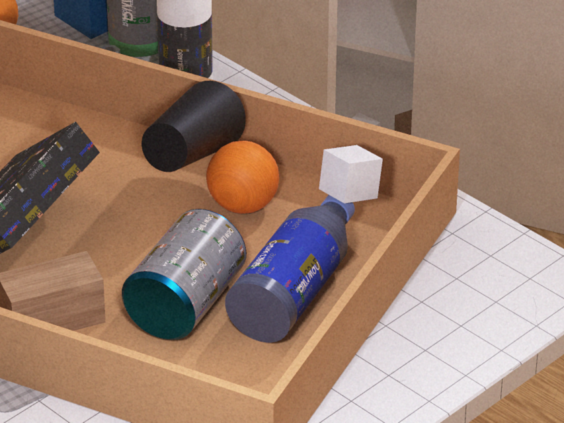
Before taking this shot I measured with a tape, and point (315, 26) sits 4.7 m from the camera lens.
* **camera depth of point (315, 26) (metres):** 4.7
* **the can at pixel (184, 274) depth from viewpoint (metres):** 3
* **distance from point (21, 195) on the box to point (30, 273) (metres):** 0.1
